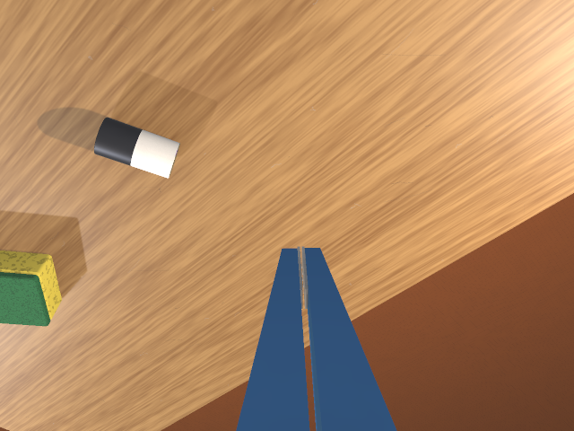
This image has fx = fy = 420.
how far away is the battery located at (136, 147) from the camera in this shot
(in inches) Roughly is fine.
I'd estimate 11 inches.
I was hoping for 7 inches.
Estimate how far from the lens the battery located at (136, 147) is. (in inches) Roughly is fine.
It's roughly 11 inches from the lens.
